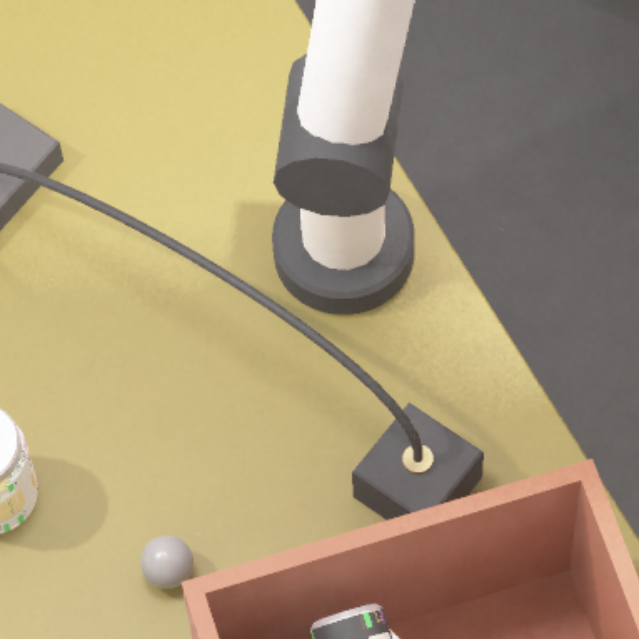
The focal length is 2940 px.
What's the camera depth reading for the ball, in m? The depth is 2.17 m.
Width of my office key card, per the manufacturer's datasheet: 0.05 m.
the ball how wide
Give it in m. Somewhere near 0.04 m.
